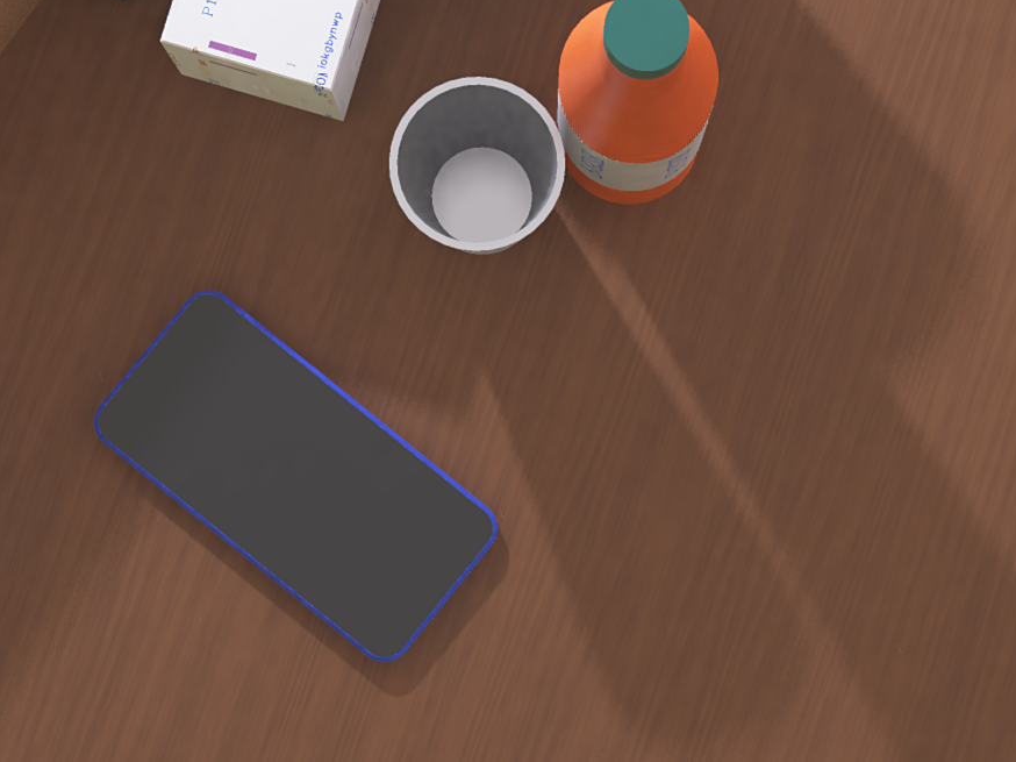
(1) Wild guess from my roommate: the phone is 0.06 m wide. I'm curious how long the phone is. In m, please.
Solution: Around 0.16 m long.
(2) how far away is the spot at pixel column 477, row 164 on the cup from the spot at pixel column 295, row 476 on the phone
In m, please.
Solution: Just about 0.15 m.
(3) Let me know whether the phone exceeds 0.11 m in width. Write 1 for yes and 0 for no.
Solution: 0
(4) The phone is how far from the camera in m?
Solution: Approximately 1.28 m.
